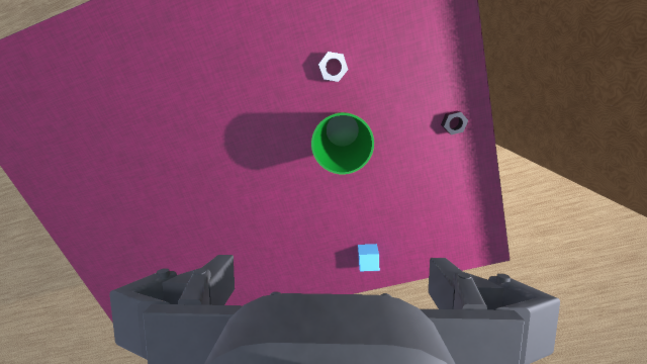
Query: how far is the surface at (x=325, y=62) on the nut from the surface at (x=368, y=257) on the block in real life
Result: About 33.8 cm
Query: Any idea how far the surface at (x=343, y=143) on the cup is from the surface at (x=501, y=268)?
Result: About 160.1 cm
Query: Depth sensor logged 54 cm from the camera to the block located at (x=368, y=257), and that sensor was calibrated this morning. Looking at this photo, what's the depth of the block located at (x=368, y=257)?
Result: 54 cm
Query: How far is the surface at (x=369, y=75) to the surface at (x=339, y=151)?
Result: About 12.6 cm
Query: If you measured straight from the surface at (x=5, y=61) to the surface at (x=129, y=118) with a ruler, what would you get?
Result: About 20.9 cm
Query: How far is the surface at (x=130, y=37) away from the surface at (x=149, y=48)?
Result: About 3 cm
